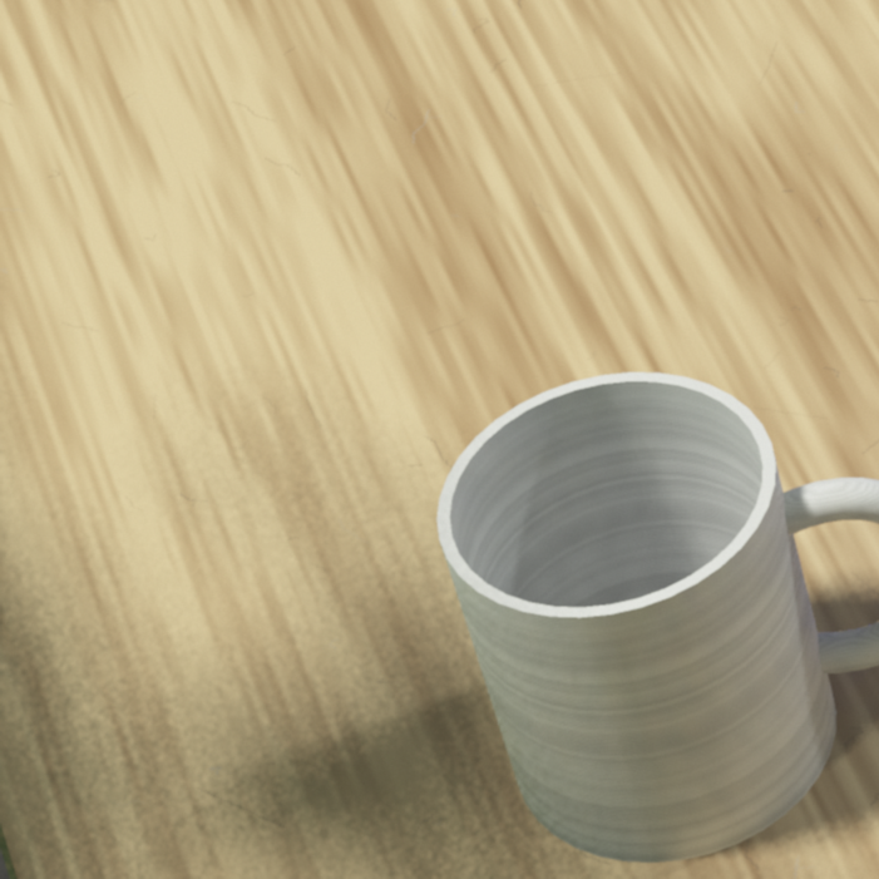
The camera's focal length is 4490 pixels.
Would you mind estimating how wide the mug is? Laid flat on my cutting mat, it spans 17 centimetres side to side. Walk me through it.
Actual span = 17.0 cm (given)
So the width is 17.0 cm.
